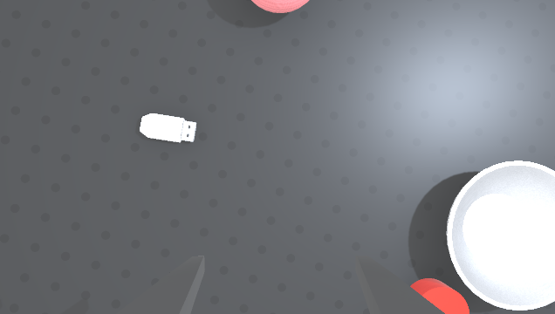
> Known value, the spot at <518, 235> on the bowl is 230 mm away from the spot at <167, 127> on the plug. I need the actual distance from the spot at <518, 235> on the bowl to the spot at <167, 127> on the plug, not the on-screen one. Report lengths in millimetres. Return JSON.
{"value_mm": 230}
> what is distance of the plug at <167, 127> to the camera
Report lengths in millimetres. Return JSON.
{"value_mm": 259}
